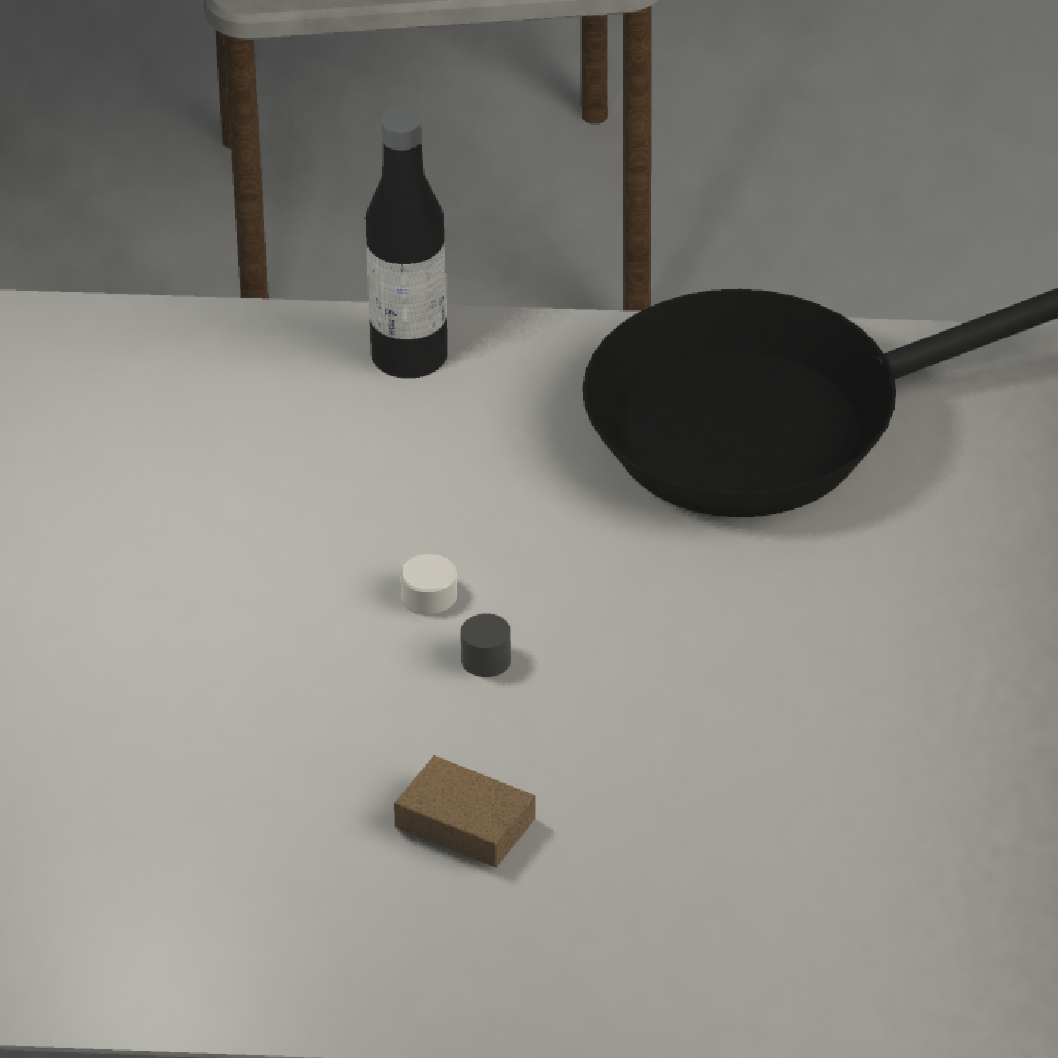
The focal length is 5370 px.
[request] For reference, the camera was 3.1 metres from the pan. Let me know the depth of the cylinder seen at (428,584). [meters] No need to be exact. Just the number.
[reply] 3
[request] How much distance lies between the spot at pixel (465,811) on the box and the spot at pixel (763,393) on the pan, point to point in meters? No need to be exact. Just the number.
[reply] 0.4
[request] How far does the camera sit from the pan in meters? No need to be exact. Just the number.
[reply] 3.1
